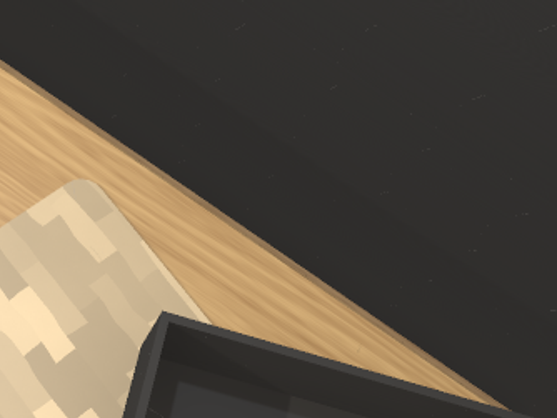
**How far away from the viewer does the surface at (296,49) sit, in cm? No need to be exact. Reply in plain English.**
Somewhere near 84cm.

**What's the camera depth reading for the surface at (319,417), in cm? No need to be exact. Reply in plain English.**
Roughly 43cm from the viewpoint.

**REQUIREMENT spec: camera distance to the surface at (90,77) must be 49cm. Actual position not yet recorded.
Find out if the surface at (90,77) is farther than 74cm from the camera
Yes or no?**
yes

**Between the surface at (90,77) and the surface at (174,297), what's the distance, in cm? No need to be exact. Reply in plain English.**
Around 71cm, point to point.

